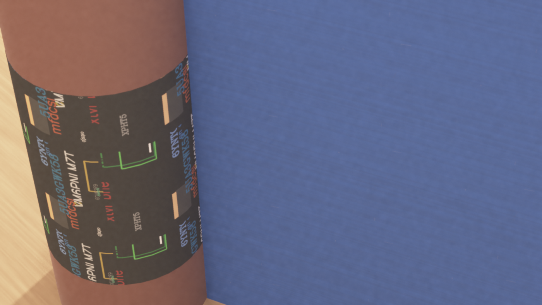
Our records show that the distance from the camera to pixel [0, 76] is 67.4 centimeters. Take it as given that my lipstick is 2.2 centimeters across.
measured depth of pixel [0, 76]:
67.4 centimeters
